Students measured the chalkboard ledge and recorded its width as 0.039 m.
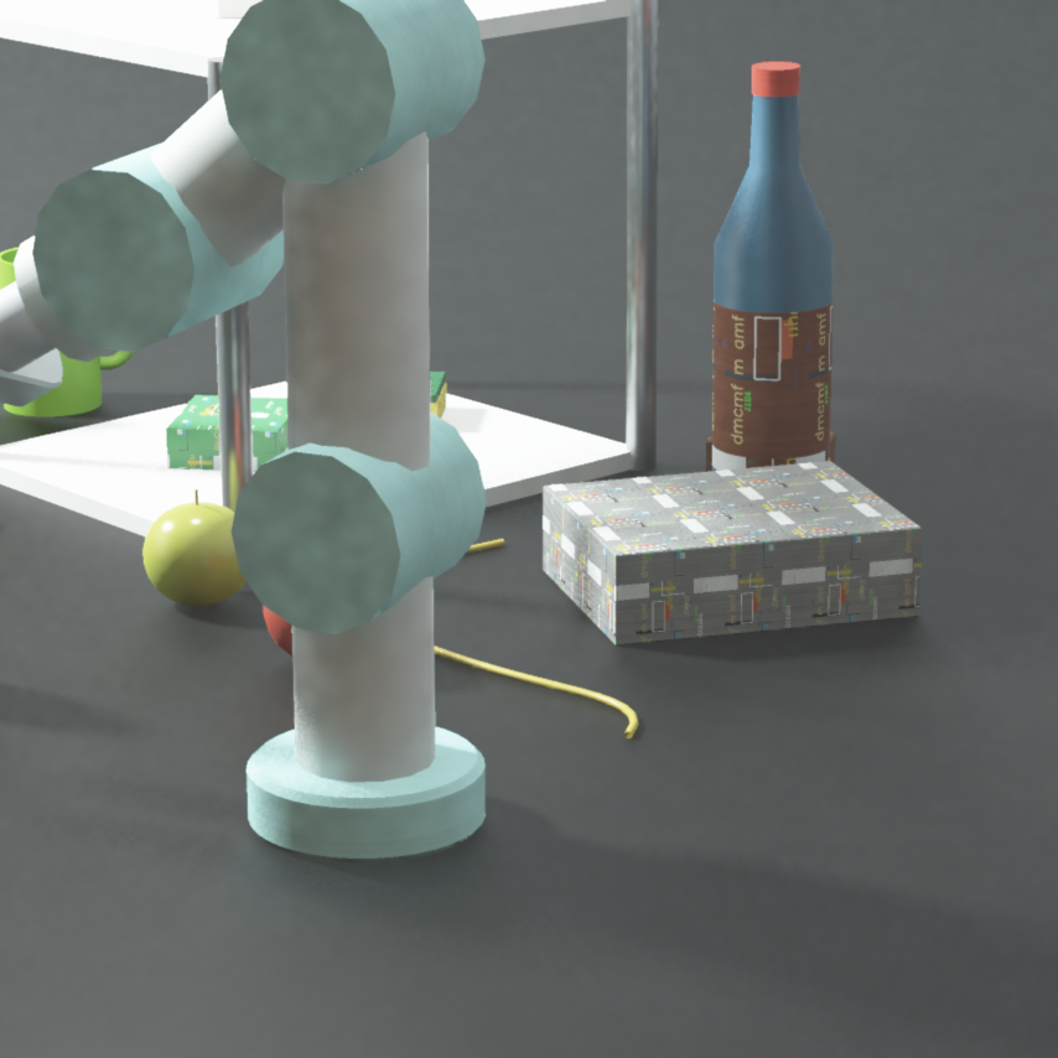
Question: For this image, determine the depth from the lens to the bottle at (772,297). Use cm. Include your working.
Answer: Physical size ~ 25.6 cm
Opposite edges: (771, 464), (775, 61)
Size in pixels = sqrt((775 - 771)**2 + (464 - 61)**2) = 403 px
Focal length ~ 3550 px
Depth = focal length * physical size / size in pixels = 3550 * 25.6 / 403 = 225.5 cm
